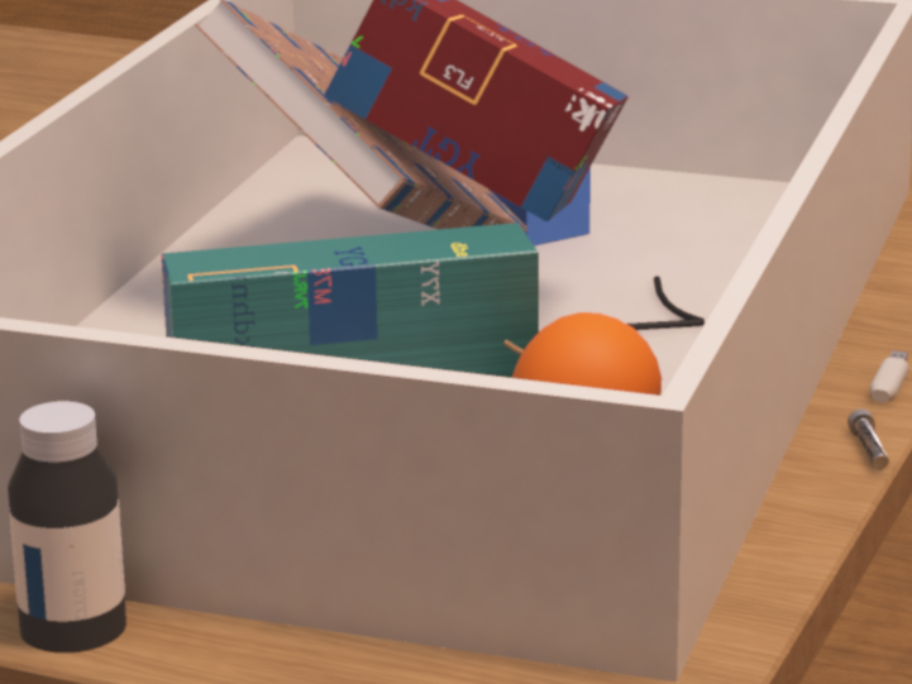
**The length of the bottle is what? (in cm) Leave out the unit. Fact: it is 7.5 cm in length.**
7.5

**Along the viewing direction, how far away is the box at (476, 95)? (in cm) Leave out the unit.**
95.3

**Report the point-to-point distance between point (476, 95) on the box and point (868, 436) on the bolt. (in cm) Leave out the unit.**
18.6

